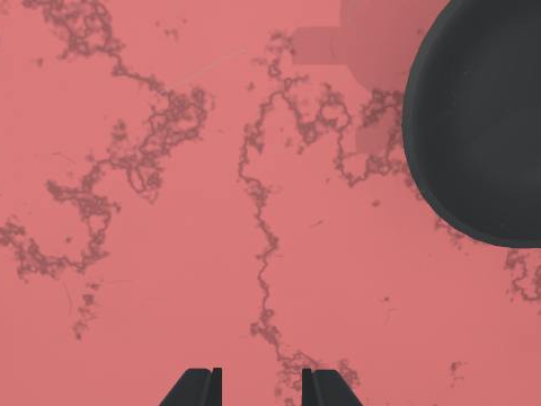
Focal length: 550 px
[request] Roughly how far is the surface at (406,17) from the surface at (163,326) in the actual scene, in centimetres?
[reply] Approximately 13.5cm.
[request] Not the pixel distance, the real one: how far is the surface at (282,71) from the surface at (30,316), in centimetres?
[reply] Around 12.4cm, point to point.
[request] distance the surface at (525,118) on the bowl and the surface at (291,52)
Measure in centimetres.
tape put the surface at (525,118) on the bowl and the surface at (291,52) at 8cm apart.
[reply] You said it's 8cm.
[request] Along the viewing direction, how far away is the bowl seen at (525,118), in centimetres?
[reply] The depth is 18cm.
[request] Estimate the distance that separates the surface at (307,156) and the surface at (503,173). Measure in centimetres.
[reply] Straight line: 6.7cm.
